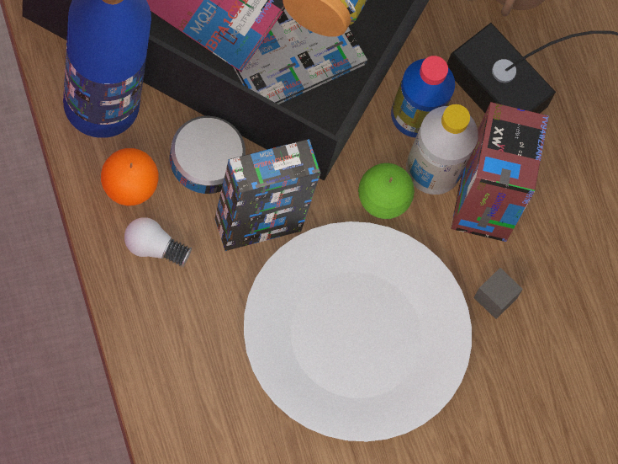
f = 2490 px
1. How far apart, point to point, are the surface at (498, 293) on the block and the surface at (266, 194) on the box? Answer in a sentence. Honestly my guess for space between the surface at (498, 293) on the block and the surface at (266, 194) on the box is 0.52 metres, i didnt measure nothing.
From the surface at (498, 293) on the block to the surface at (266, 194) on the box it is 0.31 metres.
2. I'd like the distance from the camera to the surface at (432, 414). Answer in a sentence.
Measured from the camera, the surface at (432, 414) is 2.76 metres away.
